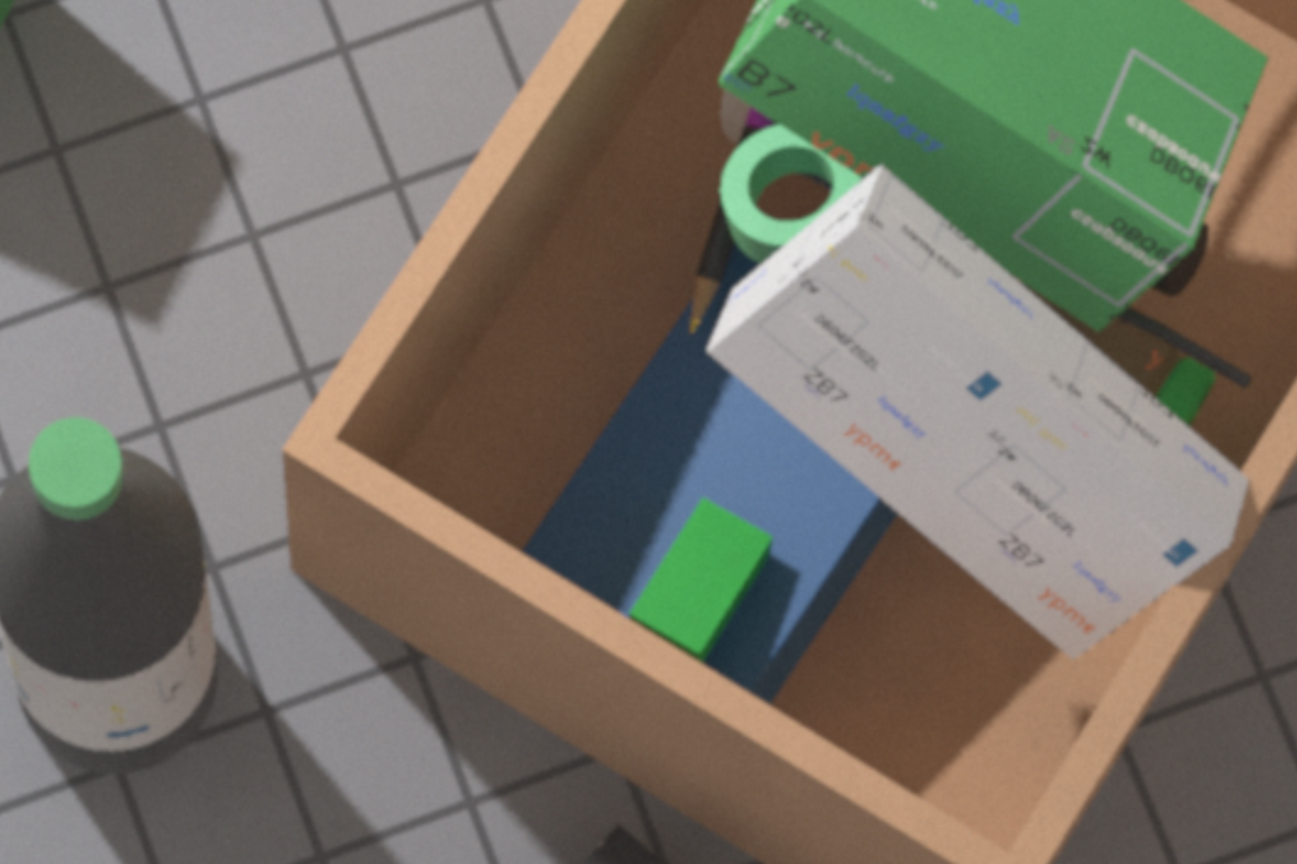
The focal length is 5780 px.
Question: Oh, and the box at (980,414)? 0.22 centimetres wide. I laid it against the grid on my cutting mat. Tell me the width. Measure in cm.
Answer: 0.22 centimetres can't be right. It looks like about 9 centimetres.

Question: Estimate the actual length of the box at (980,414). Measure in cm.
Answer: 18 centimetres.

